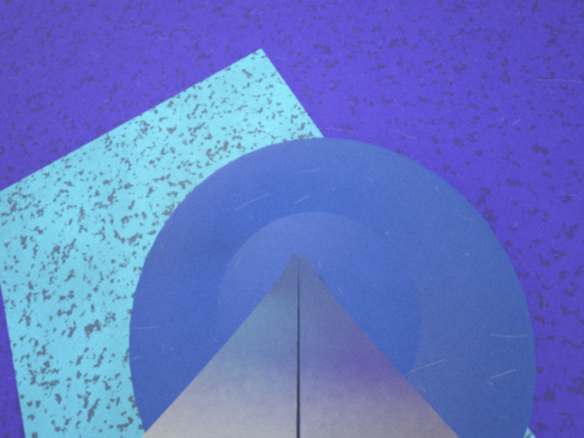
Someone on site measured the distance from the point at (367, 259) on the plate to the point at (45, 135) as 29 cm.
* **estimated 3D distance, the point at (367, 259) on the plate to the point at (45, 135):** 29 cm
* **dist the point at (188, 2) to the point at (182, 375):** 32 cm
